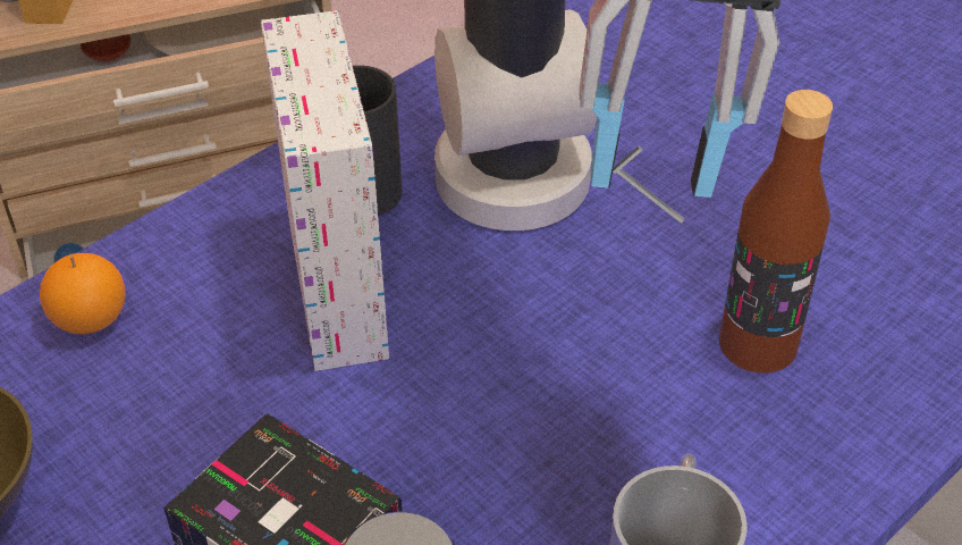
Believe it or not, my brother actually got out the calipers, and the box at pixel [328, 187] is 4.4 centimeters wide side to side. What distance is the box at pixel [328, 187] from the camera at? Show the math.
Actual size ≈ 4.4 cm (your figure)
Edge pixels: (286, 195), (374, 183)
Apparent size = √((374 − 286)² + (195 − 183)²) = 89 px
Focal length ≈ 1340 px
Distance from the camera = focal length × actual size ÷ apparent size = 1340 × 4.4 ÷ 89 = 66.2 cm
